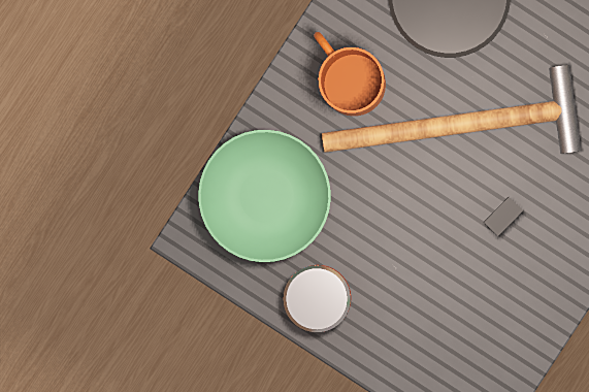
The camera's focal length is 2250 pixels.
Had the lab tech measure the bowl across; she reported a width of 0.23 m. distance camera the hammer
3.97 m.
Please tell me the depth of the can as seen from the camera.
3.96 m.
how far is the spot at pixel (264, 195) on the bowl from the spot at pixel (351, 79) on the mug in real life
0.26 m.
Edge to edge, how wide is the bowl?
0.23 m.
